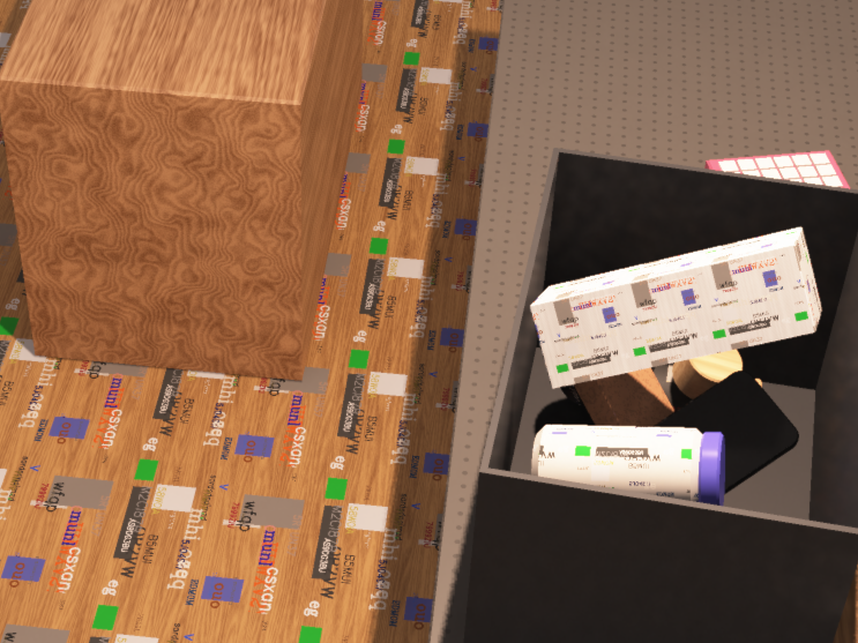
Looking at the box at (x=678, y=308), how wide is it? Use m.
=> 0.07m
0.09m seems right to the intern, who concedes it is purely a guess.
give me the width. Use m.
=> 0.07m
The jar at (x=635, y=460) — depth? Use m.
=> 1.33m
